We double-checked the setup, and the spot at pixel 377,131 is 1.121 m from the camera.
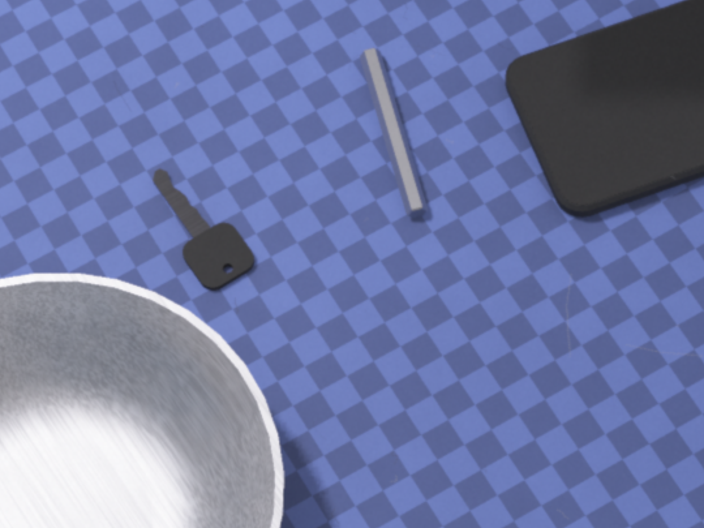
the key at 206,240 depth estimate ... 1.099 m
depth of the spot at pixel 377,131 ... 1.121 m
